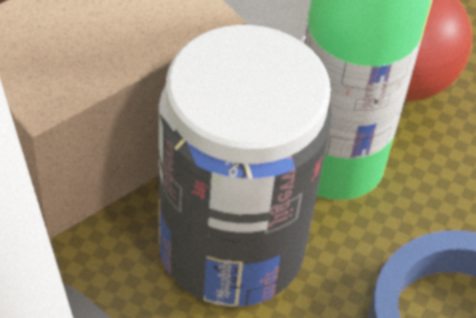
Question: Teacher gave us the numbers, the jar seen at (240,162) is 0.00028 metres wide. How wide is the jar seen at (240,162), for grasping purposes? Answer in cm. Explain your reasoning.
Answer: 0.00028 metres can't be right, so I'll go by the picture.
Depth: about 52.6 cm
Endpoints: (160, 165), (321, 165)
Size in pixels = 321 - 160 = 161 px
Focal length: about 1090 px
Actual size = depth * size in pixels / focal length = 52.6 * 161 / 1090 = 7.8 cm
